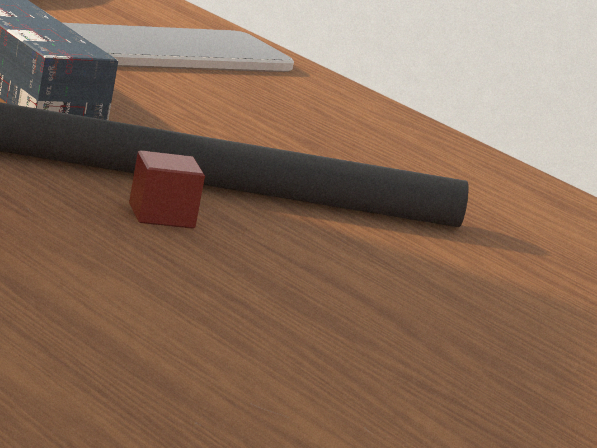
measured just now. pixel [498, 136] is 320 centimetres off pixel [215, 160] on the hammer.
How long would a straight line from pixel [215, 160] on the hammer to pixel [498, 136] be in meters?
3.2 m
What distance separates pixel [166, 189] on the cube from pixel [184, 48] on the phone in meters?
0.315 m
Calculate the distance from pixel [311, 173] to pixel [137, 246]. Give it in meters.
0.127 m
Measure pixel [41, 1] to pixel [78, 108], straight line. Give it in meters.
0.268 m
